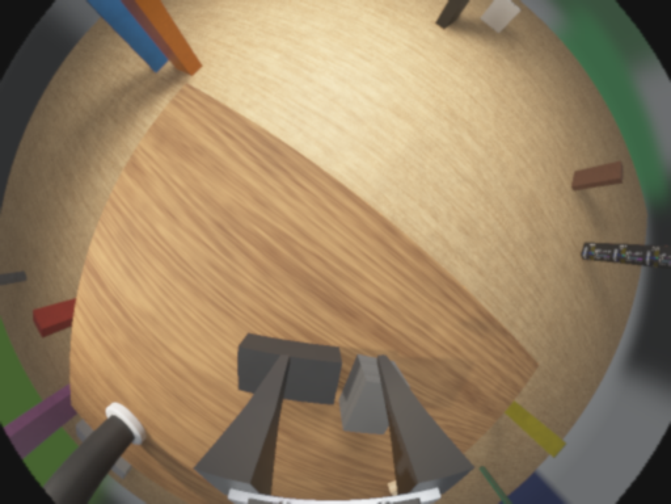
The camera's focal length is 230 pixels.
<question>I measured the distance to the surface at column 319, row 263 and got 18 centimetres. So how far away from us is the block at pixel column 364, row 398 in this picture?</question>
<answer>14.4 centimetres.</answer>
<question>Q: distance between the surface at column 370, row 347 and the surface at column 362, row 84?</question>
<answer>96.8 centimetres.</answer>
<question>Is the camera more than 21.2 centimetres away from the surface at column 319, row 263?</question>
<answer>No.</answer>
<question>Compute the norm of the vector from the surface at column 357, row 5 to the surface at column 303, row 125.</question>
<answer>87.8 centimetres.</answer>
